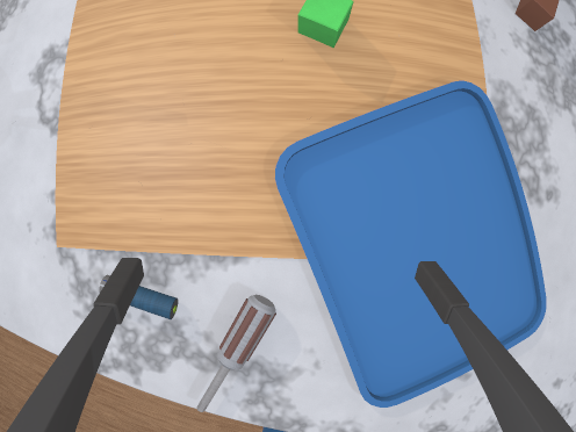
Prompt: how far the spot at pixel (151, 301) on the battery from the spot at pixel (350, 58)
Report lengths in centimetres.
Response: Around 24.3 cm

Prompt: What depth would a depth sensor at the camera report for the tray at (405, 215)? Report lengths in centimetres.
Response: Around 24.8 cm

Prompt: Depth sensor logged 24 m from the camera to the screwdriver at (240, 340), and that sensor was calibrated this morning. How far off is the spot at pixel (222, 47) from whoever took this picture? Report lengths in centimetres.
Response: Around 24.8 cm

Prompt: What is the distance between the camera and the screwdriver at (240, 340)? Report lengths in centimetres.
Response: That 24 m doesn't fit this picture. I'd estimate 23.6 cm.

